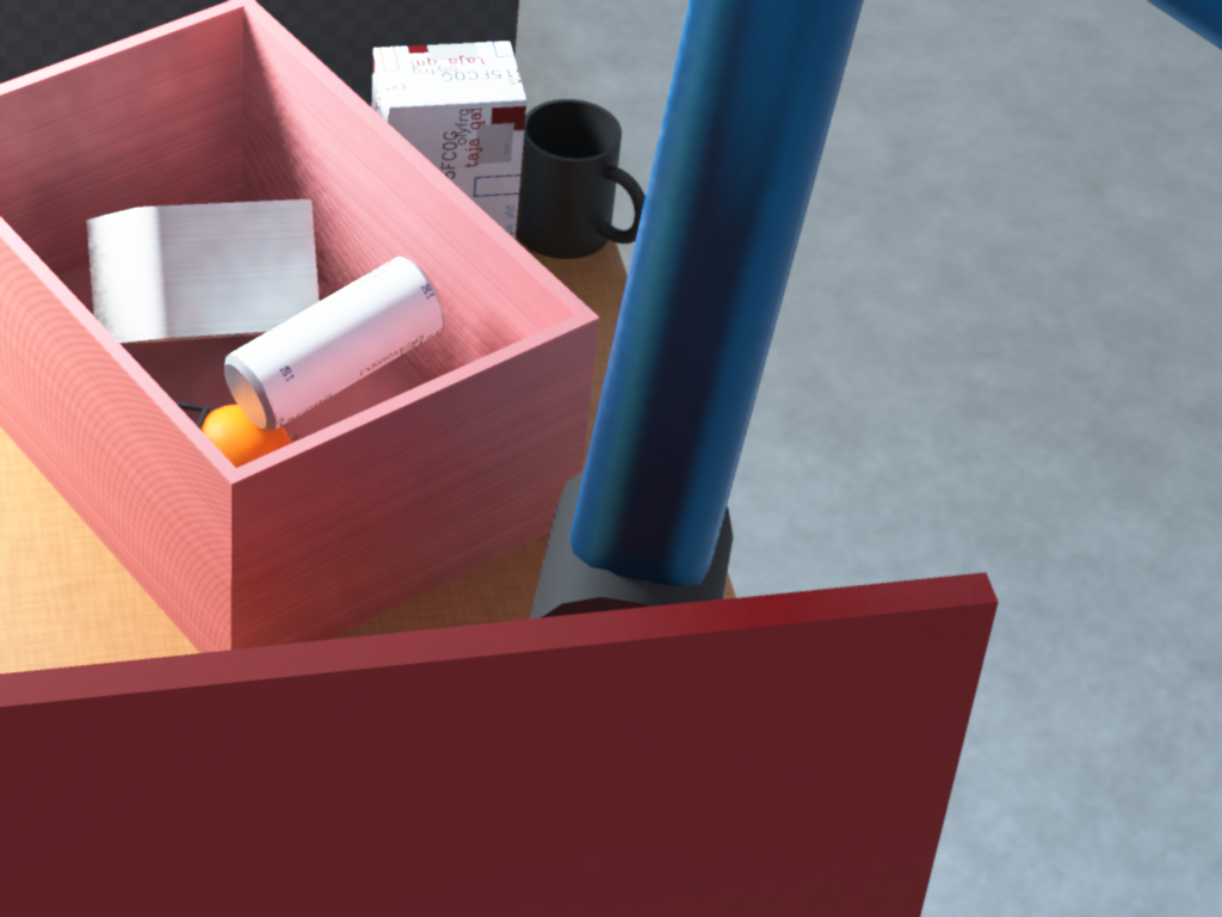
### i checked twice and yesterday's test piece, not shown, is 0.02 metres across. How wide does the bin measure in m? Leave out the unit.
0.08

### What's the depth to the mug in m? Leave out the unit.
2.14

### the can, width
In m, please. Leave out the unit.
0.05

